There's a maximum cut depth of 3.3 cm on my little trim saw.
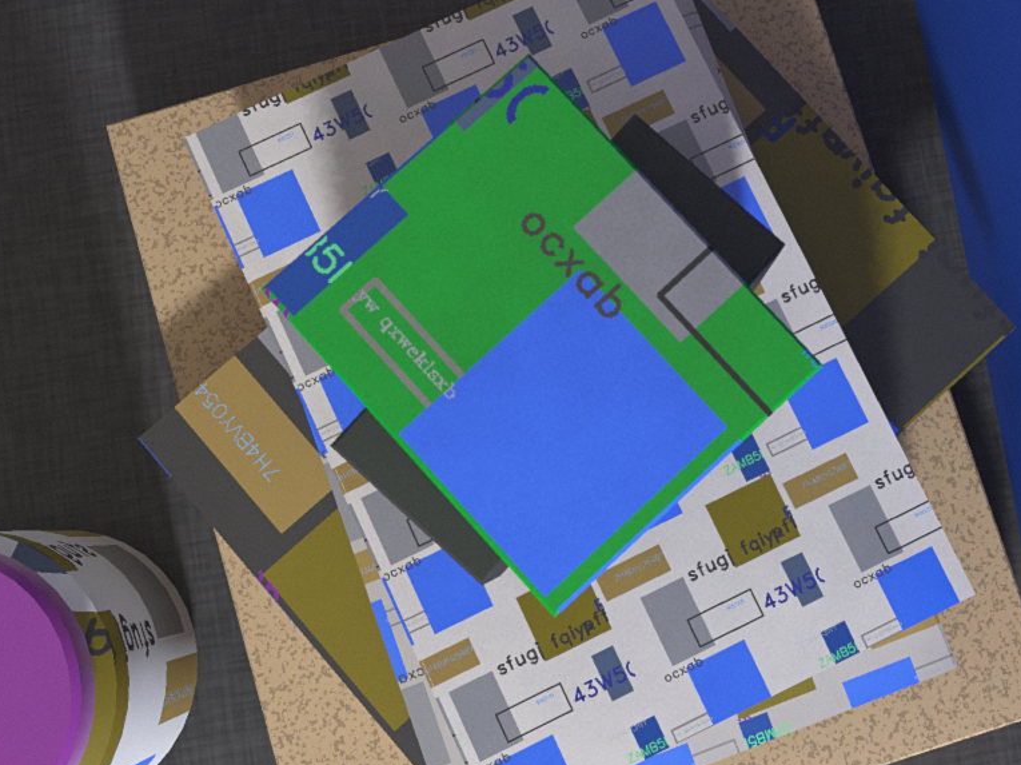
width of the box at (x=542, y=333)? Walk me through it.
Distance ≈ 30.7 cm
Edge pixels: (398, 168), (688, 491)
Apparent size = sqrt((688 - 398)^2 + (491 - 168)^2) = 434 px
Focal length ≈ 1560 px
Real size = distance * apparent size / focal length = 30.7 * 434 / 1560 = 8.5 cm
